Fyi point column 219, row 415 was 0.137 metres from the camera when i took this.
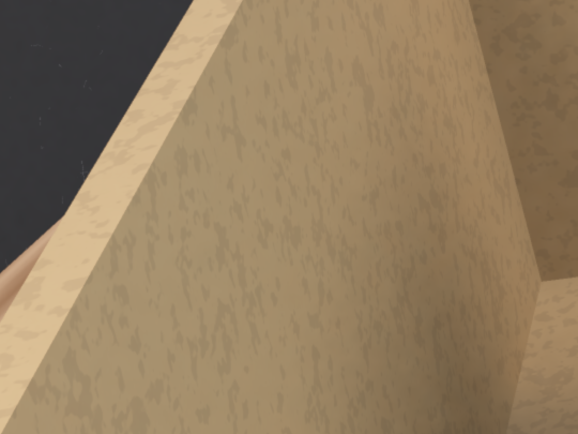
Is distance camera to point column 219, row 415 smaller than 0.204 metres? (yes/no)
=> yes
